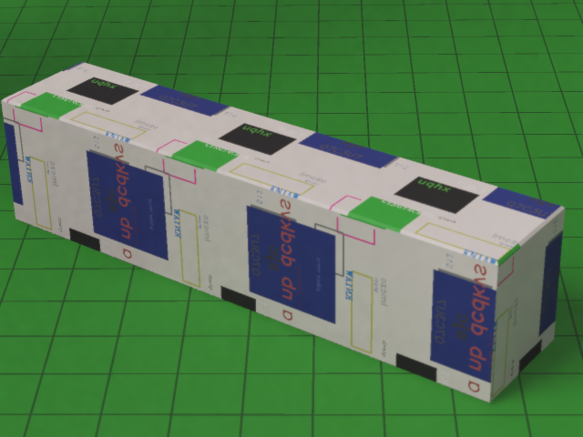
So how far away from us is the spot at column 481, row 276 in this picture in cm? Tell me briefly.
Around 39.9 centimeters.
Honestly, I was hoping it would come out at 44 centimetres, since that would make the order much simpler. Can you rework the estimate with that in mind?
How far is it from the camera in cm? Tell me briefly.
It's 39.9 centimeters away.
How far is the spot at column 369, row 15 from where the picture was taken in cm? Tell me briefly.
67.9 centimeters or so.
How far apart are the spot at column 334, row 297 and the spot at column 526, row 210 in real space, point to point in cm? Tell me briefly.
I'd say 6.2 centimeters.
